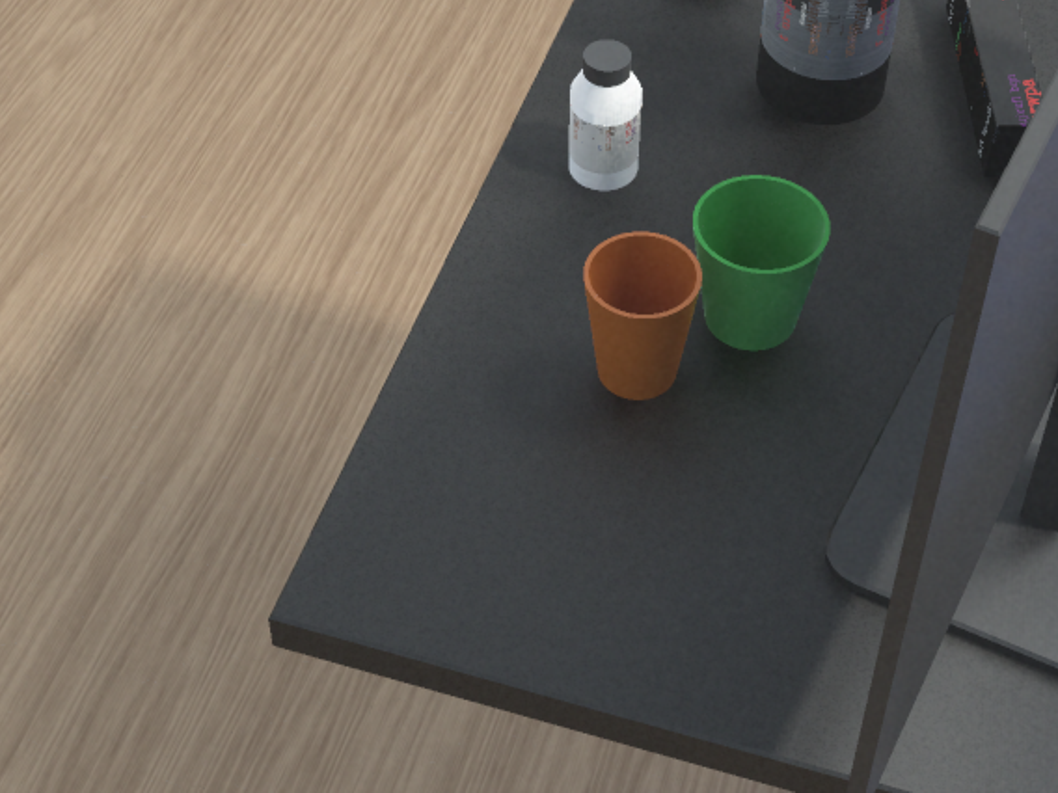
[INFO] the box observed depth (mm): 1333
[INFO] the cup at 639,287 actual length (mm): 95
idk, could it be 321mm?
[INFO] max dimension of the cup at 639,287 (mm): 95
